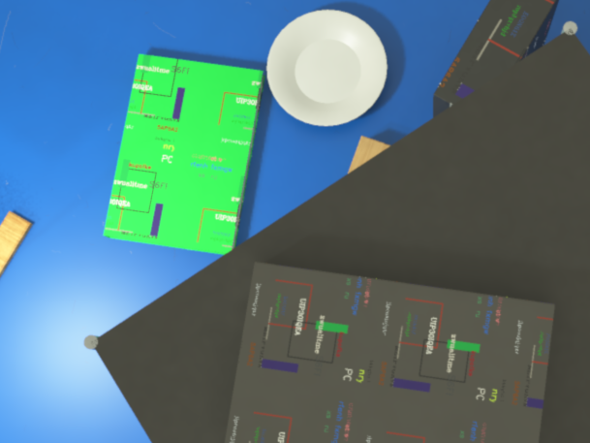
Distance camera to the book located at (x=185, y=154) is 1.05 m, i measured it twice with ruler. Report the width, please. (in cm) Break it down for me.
Distance ≈ 105.0 cm (your figure)
Edges: (121, 143), (249, 165)
Apparent span = √((249 − 121)² + (165 − 143)²) = 130 px
Focal length ≈ 1100 px
Real span = distance × apparent span / focal length = 105.0 × 130 / 1100 = 12.4 cm
